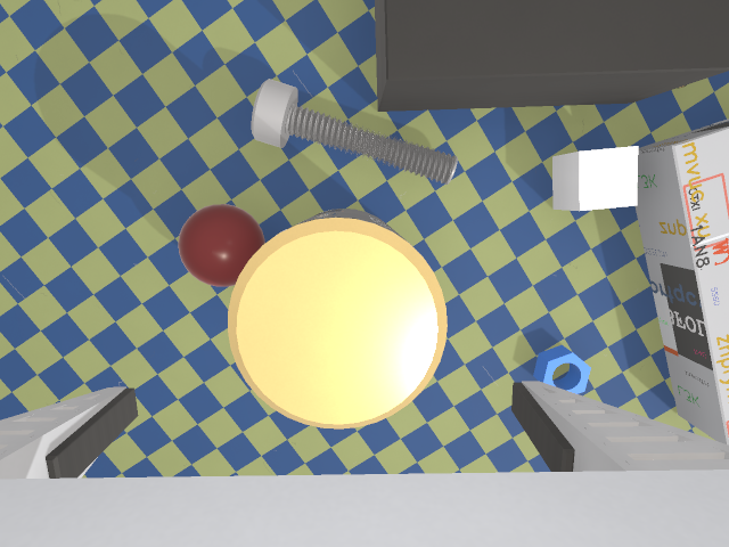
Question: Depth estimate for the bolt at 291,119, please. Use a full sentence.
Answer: Seen from the camera, the bolt at 291,119 lies at a depth of 21.3 centimeters.

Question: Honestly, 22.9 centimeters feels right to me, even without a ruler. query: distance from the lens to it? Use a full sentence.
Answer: The distance between the lens and the bolt at 291,119 is 21.3 centimeters.

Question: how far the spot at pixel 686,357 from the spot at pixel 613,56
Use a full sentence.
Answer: A straight line from the spot at pixel 686,357 to the spot at pixel 613,56 would be 17.4 centimeters long.

